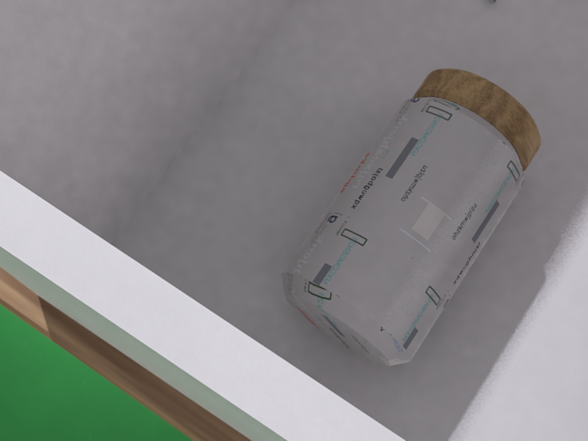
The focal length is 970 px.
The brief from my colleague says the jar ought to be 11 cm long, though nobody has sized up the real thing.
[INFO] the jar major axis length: 12.1 cm
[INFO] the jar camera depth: 36.7 cm
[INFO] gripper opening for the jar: 5.9 cm
